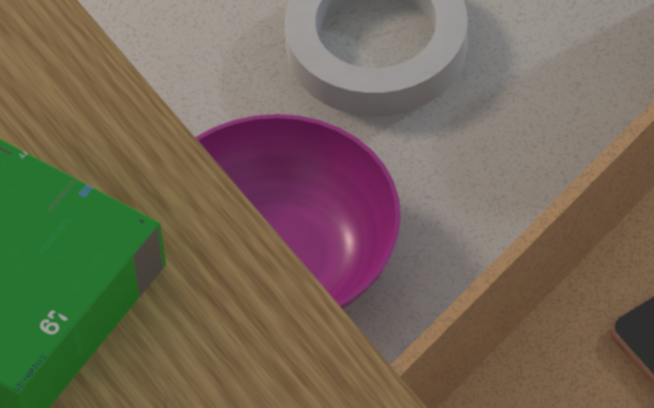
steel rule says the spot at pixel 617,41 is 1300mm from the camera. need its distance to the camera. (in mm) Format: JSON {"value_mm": 1300}
